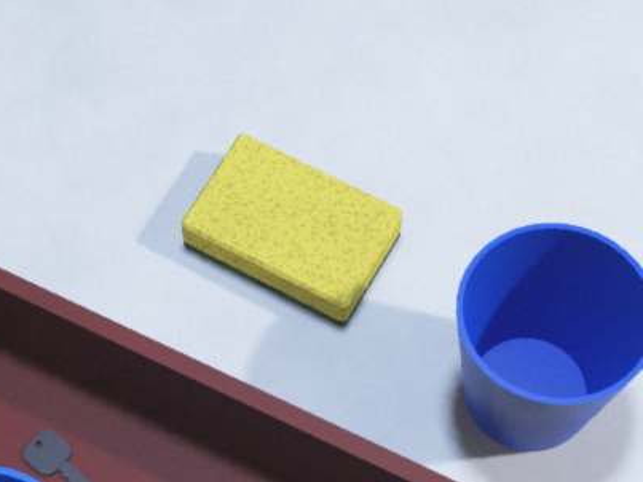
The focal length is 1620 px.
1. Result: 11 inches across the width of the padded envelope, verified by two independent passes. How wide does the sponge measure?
2.7 inches
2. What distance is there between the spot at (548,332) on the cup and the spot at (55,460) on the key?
10.2 inches
